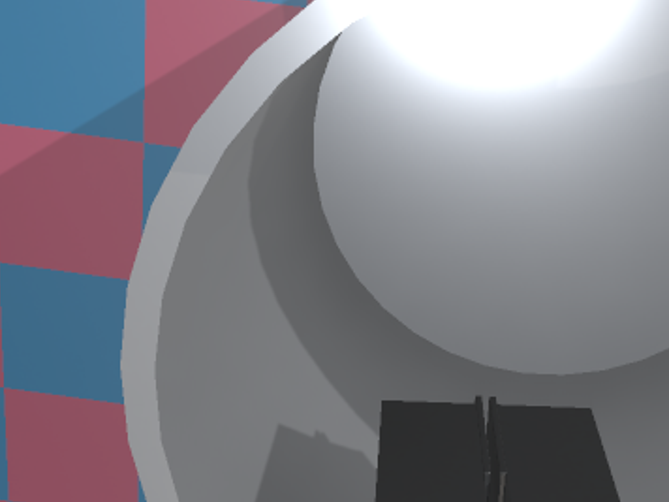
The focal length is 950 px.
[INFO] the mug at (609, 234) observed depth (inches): 6.2
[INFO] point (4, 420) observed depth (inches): 7.7
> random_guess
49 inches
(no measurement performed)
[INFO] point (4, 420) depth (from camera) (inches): 7.7
